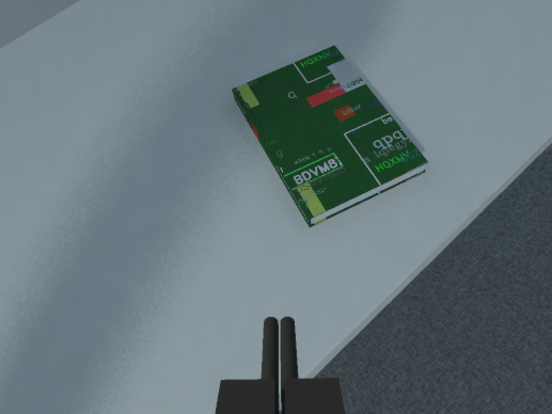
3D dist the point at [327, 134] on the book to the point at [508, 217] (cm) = 94.4
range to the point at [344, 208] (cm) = 42.2
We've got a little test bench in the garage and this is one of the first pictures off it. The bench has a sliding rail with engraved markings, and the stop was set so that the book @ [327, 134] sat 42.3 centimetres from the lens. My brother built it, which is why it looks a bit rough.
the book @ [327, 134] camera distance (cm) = 42.3
